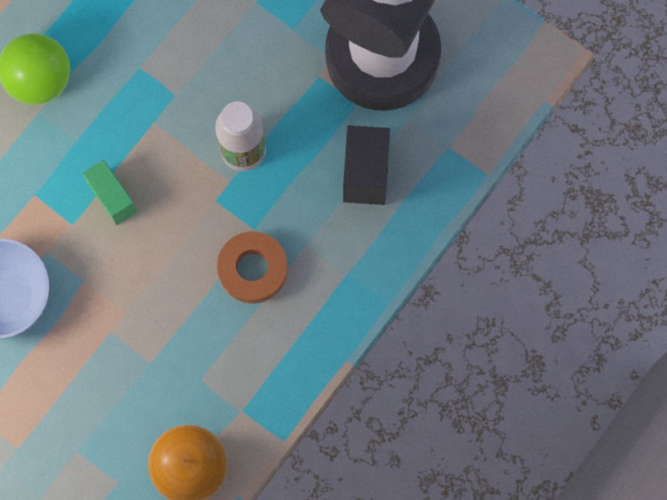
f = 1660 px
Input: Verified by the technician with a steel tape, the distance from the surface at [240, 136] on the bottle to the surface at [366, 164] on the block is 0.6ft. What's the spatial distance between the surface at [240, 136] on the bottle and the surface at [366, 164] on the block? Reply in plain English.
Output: It comes to 0.6ft.
